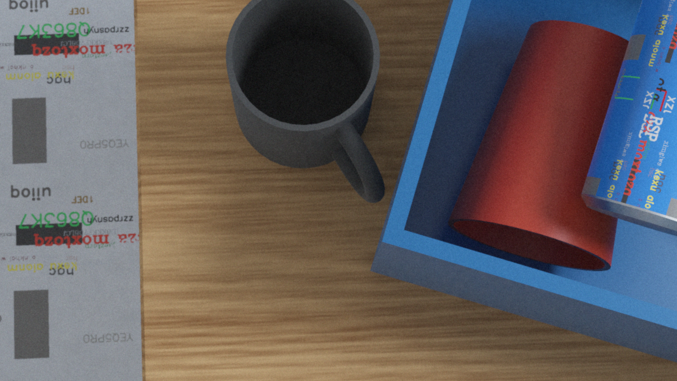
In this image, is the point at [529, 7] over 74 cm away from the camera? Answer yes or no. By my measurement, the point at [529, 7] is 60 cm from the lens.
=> No
